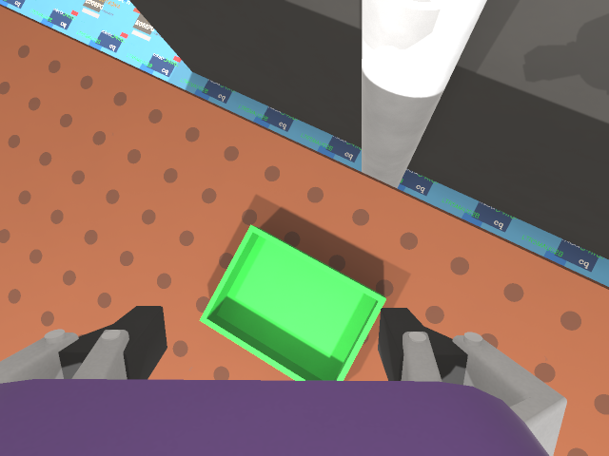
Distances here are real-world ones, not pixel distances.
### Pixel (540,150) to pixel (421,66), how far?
Approx. 0.33 metres.

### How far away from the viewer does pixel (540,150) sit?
Approx. 0.5 metres.

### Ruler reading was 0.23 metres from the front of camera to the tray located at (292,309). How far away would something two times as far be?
0.46 metres.

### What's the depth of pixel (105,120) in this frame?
Approx. 0.27 metres.

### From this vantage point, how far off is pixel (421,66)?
Approx. 0.28 metres.

